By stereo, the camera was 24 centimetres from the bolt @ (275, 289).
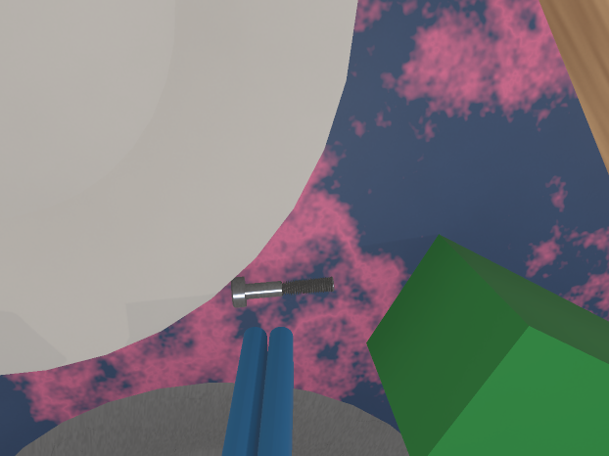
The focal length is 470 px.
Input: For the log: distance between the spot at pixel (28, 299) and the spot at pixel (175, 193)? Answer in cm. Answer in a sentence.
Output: The vector from the spot at pixel (28, 299) to the spot at pixel (175, 193) has a length of 8.7 centimetres.
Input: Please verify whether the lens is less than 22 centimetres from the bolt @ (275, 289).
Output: no
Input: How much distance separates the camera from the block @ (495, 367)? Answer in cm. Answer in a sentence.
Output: Measured from the camera, the block @ (495, 367) is 17.5 centimetres away.
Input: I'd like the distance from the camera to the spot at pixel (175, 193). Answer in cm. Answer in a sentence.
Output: The camera is separated from the spot at pixel (175, 193) by 21.4 centimetres.
